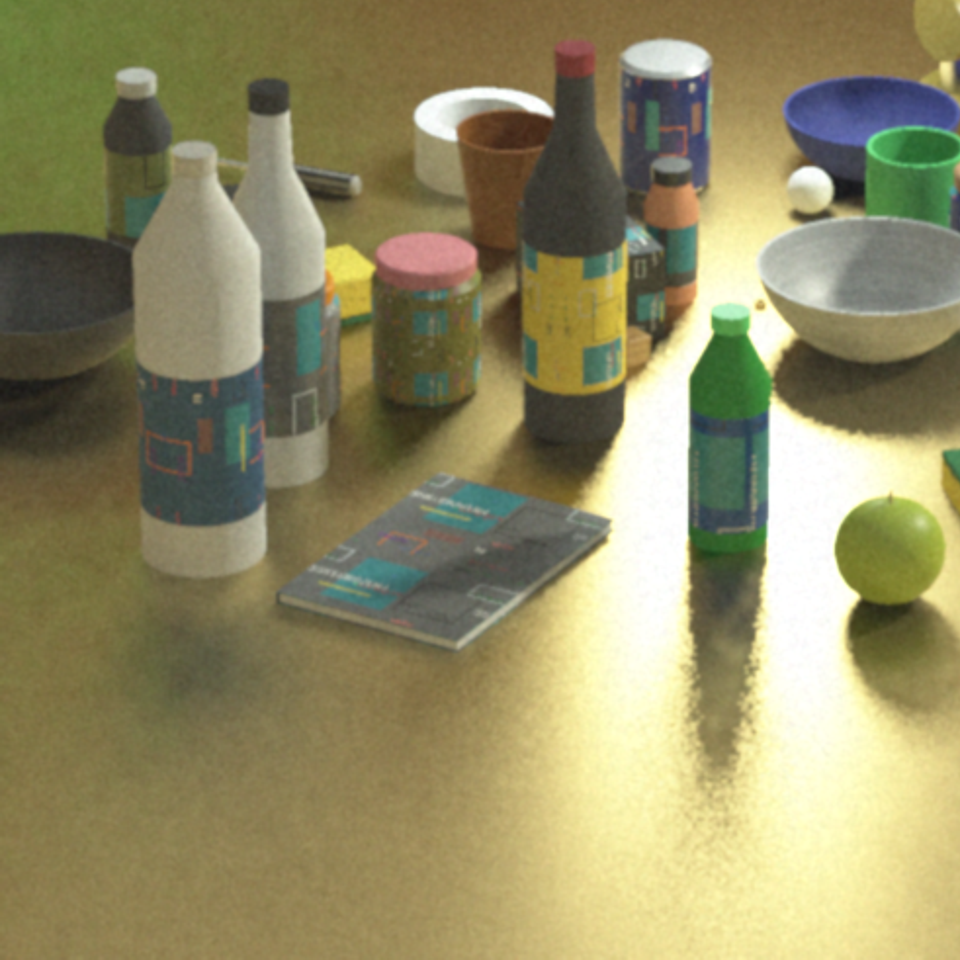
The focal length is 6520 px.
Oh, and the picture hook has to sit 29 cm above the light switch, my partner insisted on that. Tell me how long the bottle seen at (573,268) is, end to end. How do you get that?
Distance from the camera ≈ 477.3 cm
Edges: (573, 40), (573, 440)
Apparent size = 440 − 40 = 400 px
Actual size = distance from the camera × apparent size ÷ focal length = 477.3 × 400 ÷ 6520 = 29.3 cm
